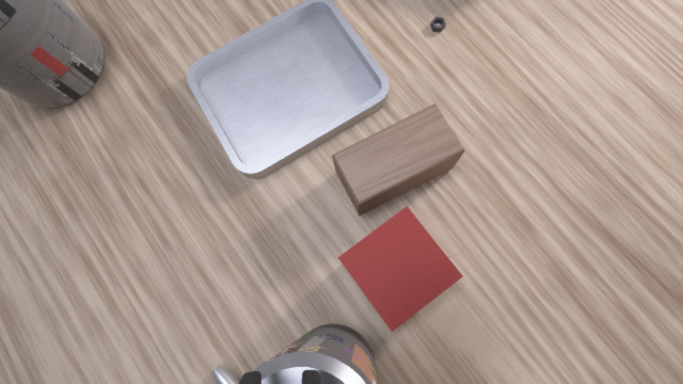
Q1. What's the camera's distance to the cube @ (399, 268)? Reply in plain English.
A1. That's 22 cm.

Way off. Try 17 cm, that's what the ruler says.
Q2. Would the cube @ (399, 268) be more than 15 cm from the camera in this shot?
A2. Yep.

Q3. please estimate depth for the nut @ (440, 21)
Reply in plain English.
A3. 24 cm.

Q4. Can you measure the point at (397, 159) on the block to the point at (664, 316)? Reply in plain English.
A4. It comes to 15 cm.

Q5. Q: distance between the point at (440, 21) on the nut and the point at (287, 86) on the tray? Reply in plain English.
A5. It comes to 9 cm.

